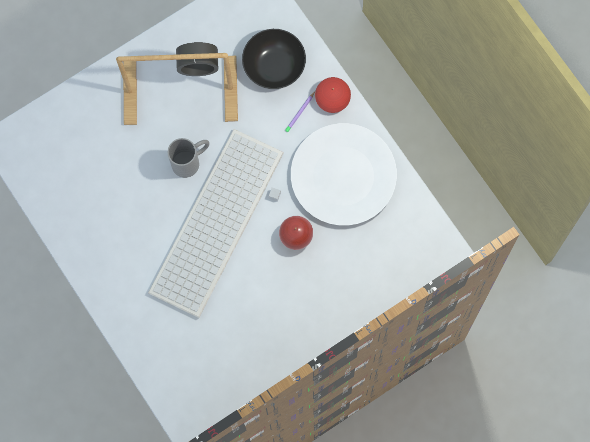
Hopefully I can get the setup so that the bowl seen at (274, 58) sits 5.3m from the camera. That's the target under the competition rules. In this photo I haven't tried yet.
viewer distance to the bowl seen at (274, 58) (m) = 3.85
